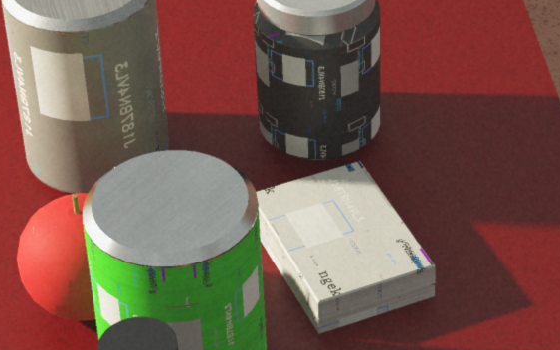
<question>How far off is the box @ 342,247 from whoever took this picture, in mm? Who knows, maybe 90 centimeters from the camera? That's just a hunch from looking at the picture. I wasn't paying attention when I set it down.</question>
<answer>916</answer>
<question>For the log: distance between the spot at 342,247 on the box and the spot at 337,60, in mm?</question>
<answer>98</answer>
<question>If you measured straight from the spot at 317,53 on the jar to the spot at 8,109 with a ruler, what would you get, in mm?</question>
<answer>191</answer>
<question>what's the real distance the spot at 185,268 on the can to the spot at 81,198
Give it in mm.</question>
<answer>127</answer>
